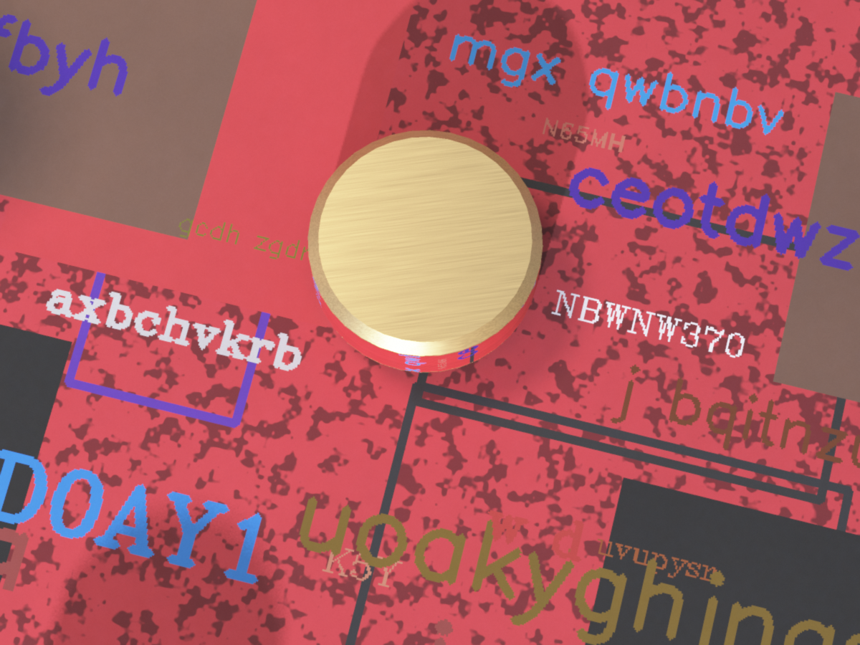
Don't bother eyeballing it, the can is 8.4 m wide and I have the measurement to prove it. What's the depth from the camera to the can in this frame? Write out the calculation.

8.4 m can't be right, so I'll go by the picture.
Real size ≈ 8.4 cm
Edges: (308, 236), (539, 265)
Size in pixels = √((539 - 308)² + (265 - 236)²) = 233 px
Focal length ≈ 2120 px
Depth = focal length × real size / size in pixels = 2120 × 8.4 / 233 = 76.4 cm
